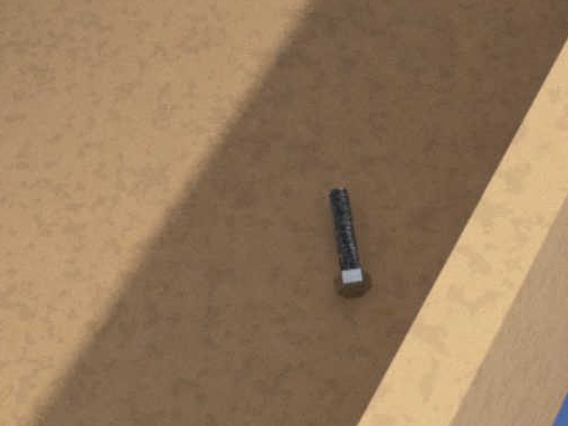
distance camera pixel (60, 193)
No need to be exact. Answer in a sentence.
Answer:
The distance from the camera to pixel (60, 193) is 9 inches.
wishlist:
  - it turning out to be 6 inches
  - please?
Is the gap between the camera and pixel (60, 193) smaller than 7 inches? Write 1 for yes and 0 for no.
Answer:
0
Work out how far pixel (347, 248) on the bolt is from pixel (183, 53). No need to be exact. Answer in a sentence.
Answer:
The direct distance between pixel (347, 248) on the bolt and pixel (183, 53) works out to 2 inches.
